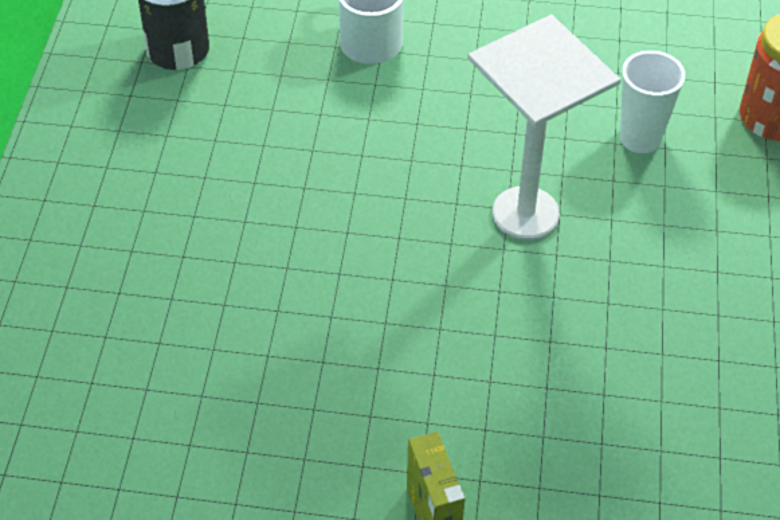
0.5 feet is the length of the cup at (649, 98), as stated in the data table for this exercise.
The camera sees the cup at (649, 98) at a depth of 7.1 feet.
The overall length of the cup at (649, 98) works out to 0.5 feet.
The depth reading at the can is 7.6 feet.
